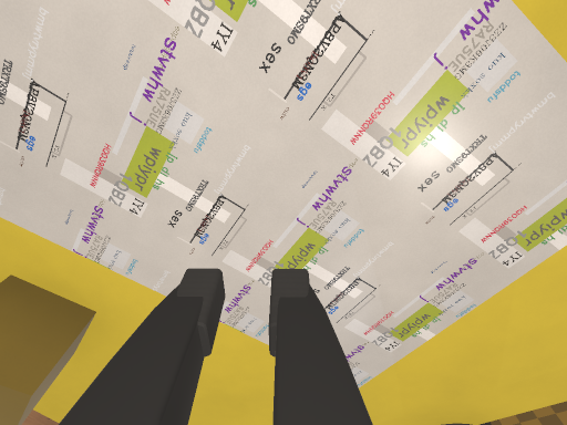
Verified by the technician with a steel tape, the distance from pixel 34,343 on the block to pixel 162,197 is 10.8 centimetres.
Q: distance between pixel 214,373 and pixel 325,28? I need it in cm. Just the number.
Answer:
22.7
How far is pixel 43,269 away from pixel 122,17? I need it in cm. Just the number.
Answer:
14.8
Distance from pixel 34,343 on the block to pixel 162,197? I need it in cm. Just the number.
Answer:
10.8
